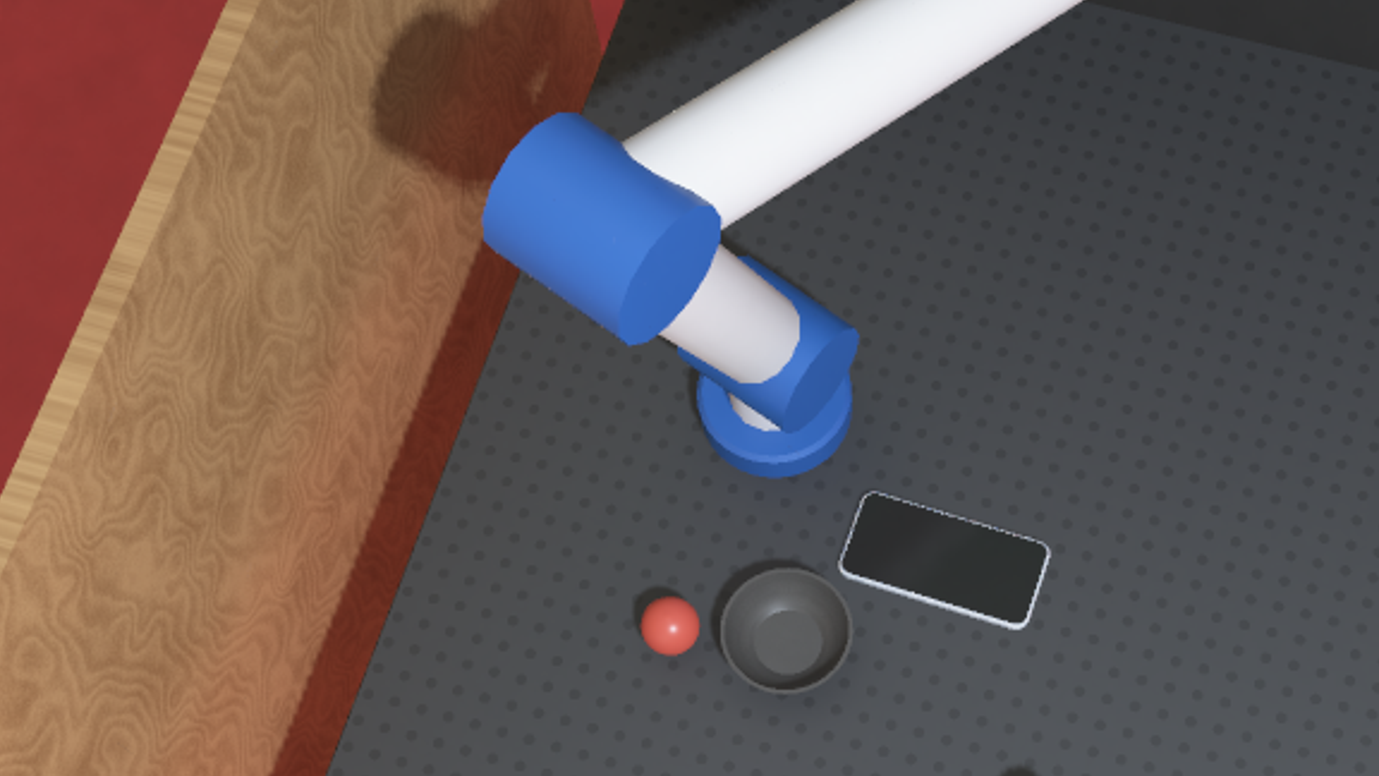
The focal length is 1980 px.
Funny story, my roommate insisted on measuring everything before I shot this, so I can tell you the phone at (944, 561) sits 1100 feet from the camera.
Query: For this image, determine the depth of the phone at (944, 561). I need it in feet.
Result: 1100 feet can't be right. It looks like about 4.8 feet.
